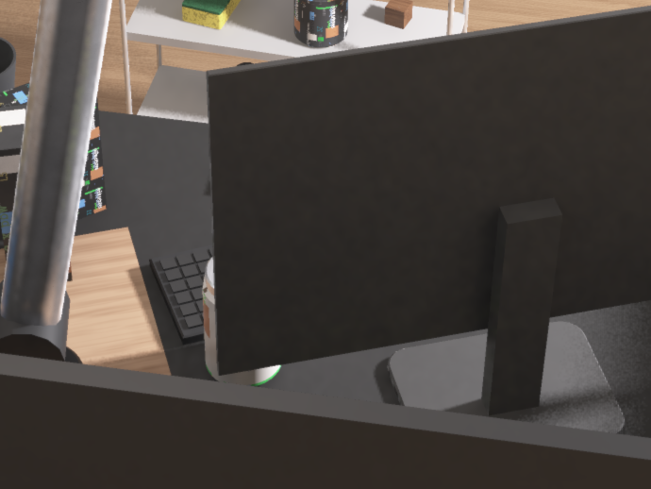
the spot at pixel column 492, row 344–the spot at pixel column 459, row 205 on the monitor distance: 0.2 meters
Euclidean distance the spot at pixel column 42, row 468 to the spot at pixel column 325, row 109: 0.5 meters
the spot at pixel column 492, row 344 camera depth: 2 meters
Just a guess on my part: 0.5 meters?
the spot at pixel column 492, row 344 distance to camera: 2 meters
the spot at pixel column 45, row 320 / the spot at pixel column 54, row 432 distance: 0.5 meters
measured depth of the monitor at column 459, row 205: 1.9 meters
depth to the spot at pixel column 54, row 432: 1.5 meters
